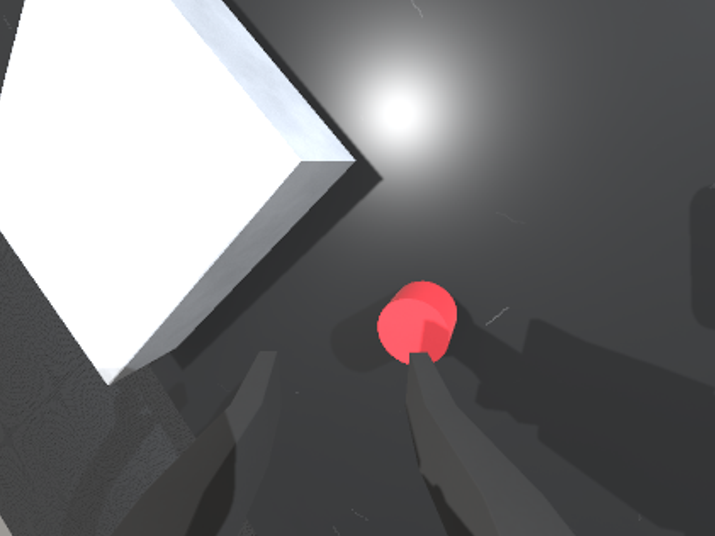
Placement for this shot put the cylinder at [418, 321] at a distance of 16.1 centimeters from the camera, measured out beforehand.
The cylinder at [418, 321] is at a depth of 16.1 centimeters.
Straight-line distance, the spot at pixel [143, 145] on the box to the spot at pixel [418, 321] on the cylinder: 15 centimeters.
